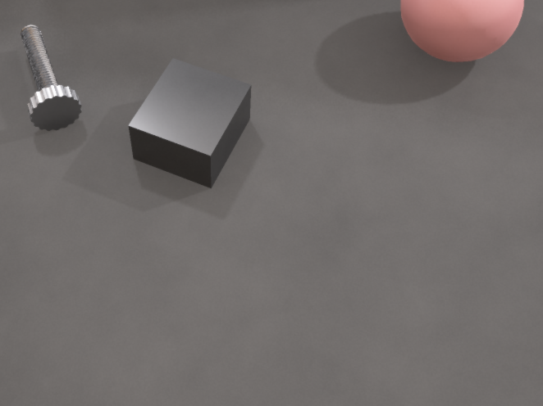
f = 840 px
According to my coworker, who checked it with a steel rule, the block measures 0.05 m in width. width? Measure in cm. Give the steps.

Actual span = 5.0 cm (your figure)
There's nothing to calculate: the width is 5.0 cm.
